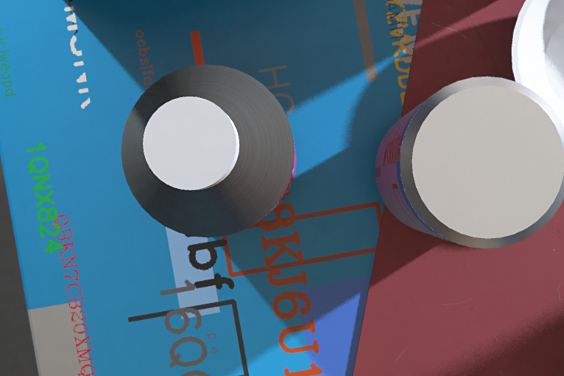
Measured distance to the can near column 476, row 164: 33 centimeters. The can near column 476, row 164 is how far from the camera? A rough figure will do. The camera is 33 centimeters from the can near column 476, row 164.
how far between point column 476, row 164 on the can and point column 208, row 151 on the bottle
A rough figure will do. Straight line: 11 centimeters.
